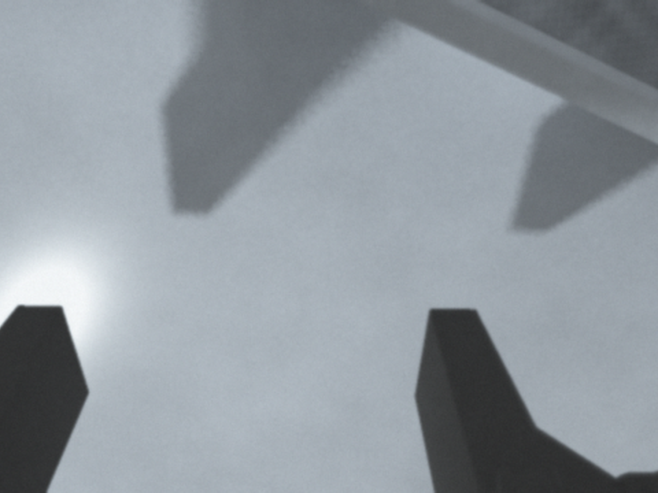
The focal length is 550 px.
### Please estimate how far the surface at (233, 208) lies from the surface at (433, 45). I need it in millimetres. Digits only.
49

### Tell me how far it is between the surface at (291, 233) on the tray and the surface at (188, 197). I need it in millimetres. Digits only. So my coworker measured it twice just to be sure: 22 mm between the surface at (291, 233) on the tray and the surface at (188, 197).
22

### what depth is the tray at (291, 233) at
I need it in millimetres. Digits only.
114

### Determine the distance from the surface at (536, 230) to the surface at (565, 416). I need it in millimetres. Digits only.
56

